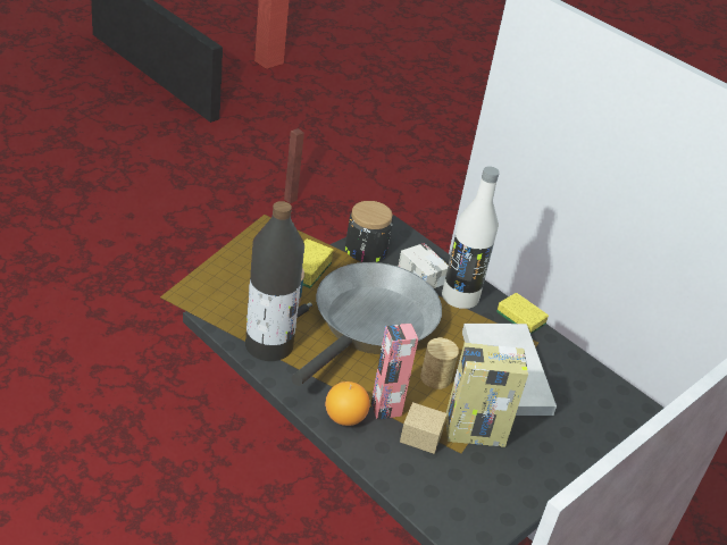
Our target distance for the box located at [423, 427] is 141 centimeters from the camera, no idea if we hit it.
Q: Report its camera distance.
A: 170 centimeters
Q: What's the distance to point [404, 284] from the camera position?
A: 202 centimeters
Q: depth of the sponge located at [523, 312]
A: 200 centimeters
